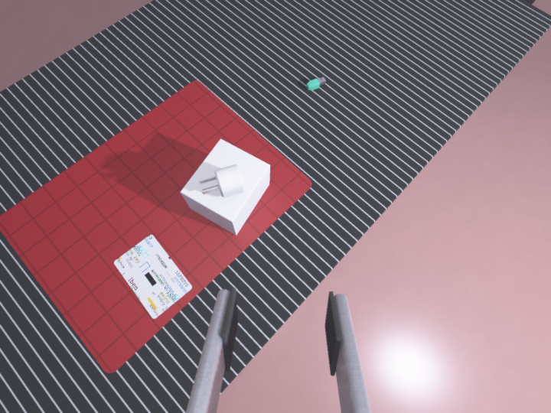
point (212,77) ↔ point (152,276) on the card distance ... 12 inches.
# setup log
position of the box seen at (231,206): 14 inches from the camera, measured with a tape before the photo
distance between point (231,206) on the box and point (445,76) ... 17 inches.
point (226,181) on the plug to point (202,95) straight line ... 8 inches.
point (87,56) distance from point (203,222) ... 13 inches.
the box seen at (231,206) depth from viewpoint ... 14 inches.
